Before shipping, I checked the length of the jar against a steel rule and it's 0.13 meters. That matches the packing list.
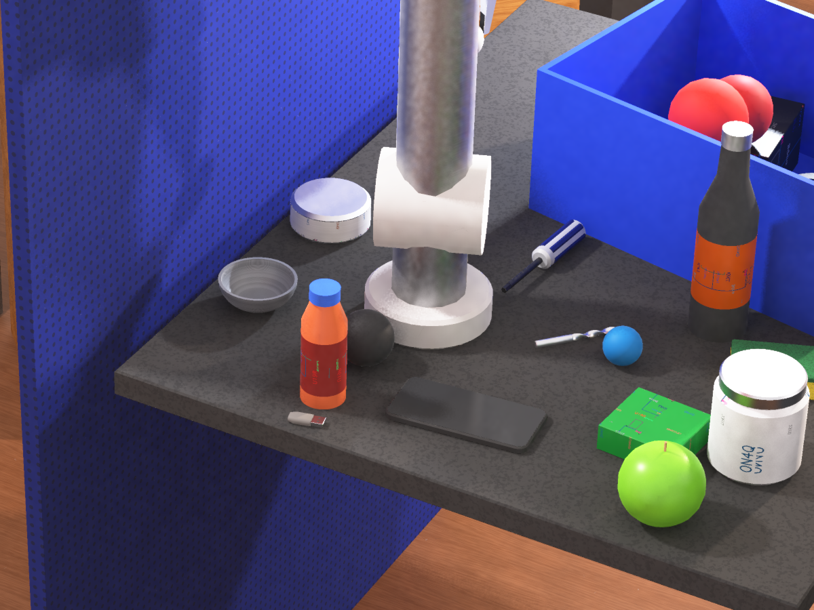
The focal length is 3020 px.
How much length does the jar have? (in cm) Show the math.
Physical span ≈ 13.0 cm, as given
So the length is 13.0 cm.
